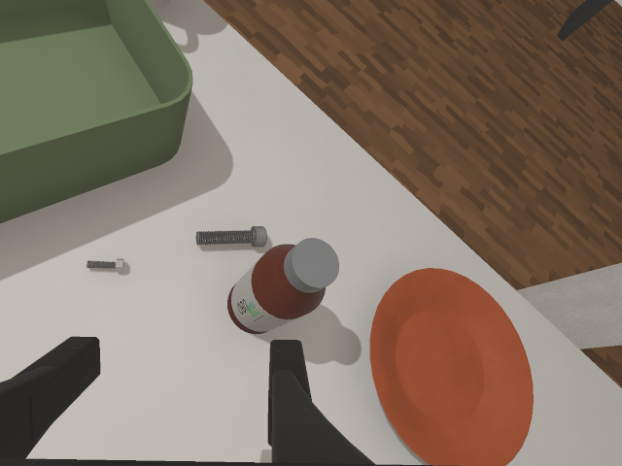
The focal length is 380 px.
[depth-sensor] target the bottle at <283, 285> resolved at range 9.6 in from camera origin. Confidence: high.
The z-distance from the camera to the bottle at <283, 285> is 9.6 in.
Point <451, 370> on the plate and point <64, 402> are 14.9 in apart.
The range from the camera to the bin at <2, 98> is 12.3 in.
